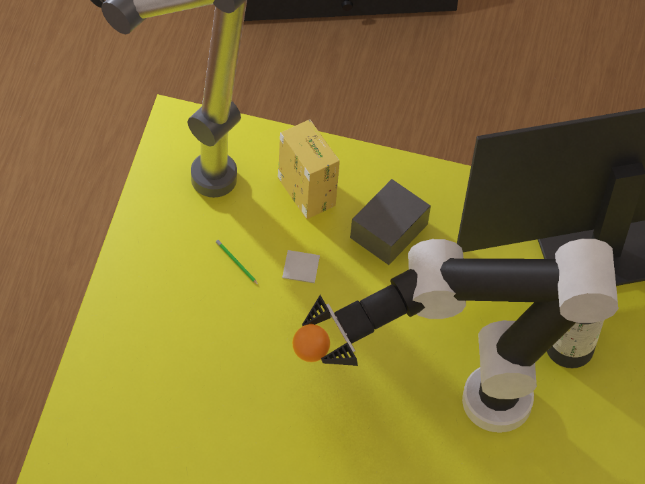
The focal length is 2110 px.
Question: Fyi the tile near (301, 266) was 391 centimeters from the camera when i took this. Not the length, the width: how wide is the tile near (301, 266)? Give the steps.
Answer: Distance = 391.0 cm (given)
Endpoints: (285, 264), (317, 269)
Span in the image = √((317 - 285)² + (269 - 264)²) = 32 px
Actual span = distance · span in the image / focal length = 391.0 · 32 / 2110 = 5.9 cm
